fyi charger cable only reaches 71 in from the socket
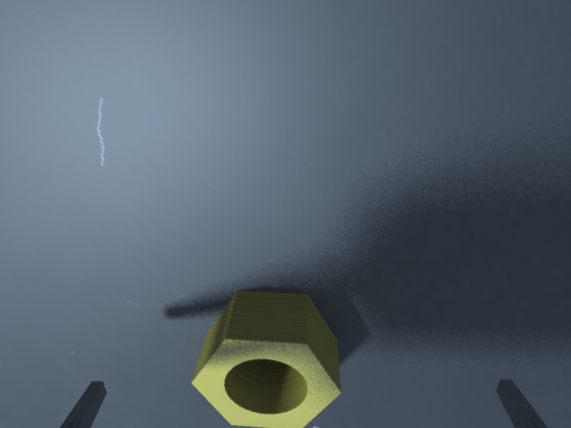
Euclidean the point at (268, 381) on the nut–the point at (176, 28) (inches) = 4.3
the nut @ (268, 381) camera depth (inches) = 5.2
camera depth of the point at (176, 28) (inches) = 3.5
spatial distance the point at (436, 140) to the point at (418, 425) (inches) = 4.6
